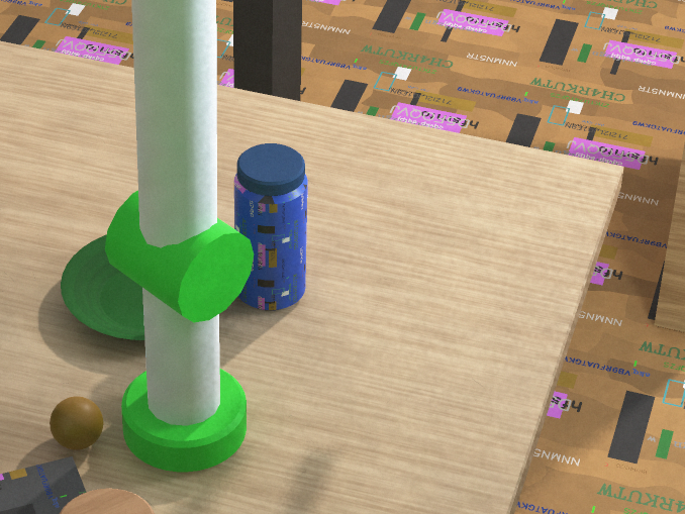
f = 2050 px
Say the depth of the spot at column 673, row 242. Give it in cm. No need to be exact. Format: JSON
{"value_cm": 288}
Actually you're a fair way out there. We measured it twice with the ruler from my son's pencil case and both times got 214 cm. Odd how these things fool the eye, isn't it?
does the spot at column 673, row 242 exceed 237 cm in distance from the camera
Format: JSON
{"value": false}
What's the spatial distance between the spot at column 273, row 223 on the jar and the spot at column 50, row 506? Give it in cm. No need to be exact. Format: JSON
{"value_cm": 23}
